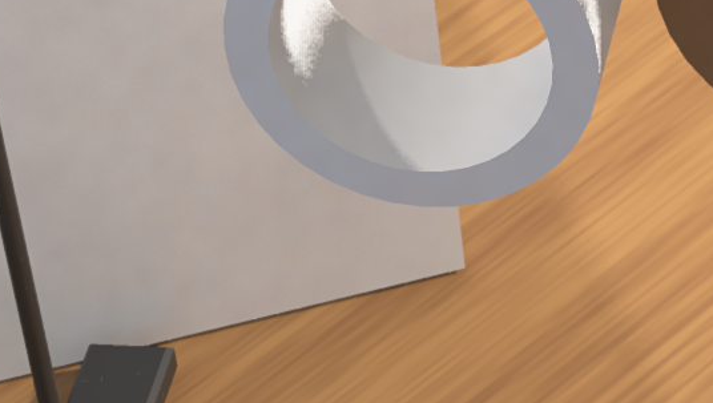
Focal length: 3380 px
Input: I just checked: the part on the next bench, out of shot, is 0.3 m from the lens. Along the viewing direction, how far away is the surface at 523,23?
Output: 1.29 m
